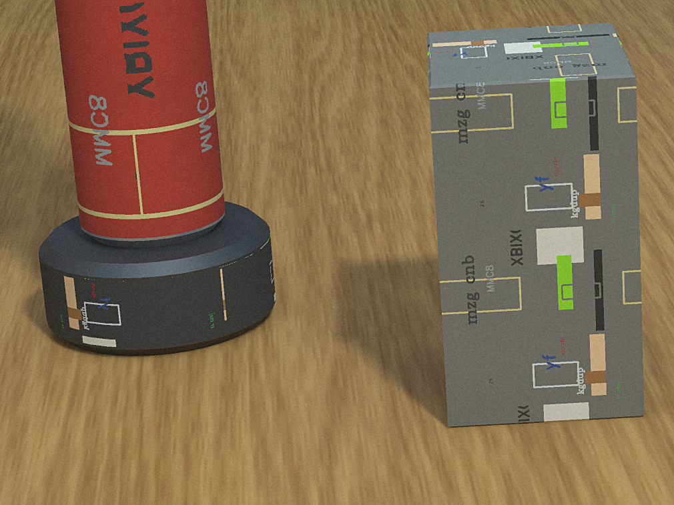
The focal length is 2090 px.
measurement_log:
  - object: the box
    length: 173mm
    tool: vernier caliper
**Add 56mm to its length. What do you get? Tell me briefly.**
It works out to 229mm.

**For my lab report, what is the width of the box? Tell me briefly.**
82mm

